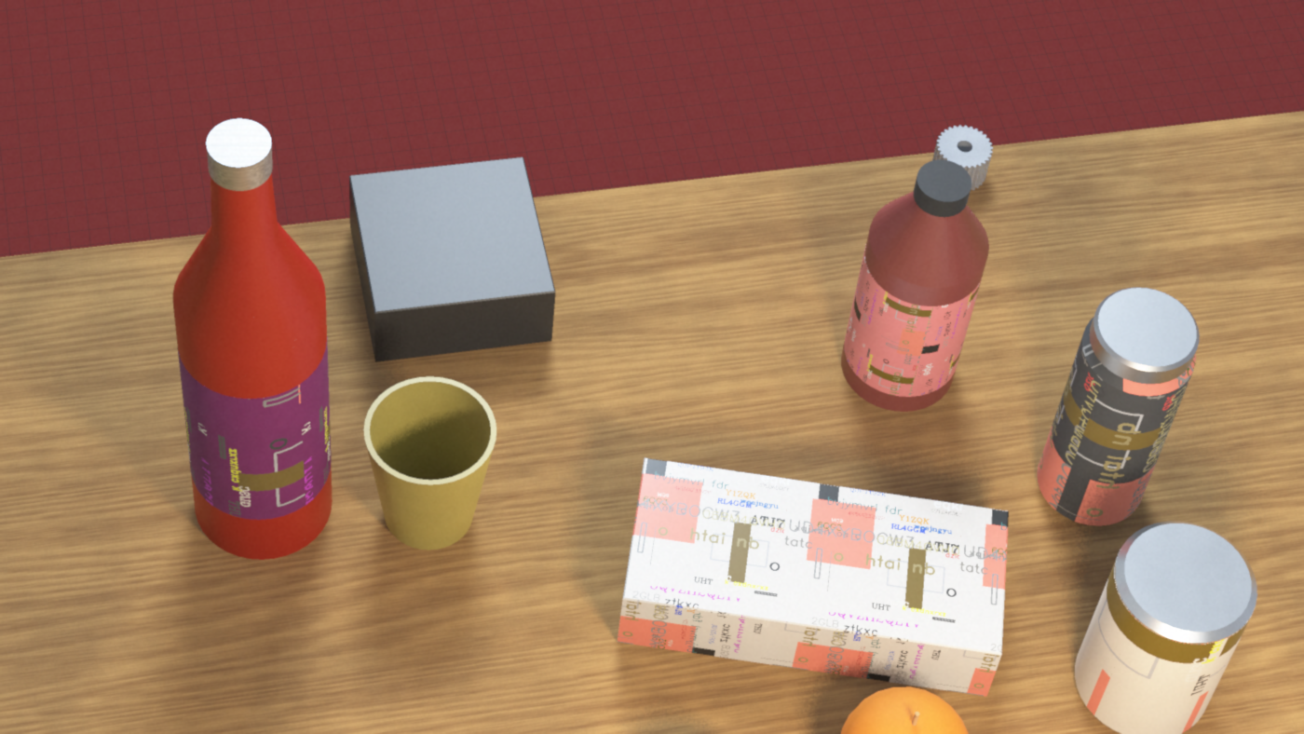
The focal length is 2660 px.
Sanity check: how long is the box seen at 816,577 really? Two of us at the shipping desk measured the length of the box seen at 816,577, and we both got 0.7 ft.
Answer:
0.7 ft
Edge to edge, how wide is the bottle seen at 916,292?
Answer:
0.2 ft
